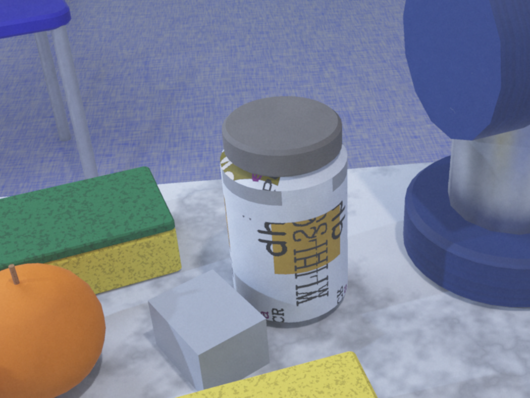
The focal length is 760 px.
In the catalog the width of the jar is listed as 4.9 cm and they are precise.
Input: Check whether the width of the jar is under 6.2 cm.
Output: yes
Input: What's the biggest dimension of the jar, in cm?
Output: around 9.4 cm
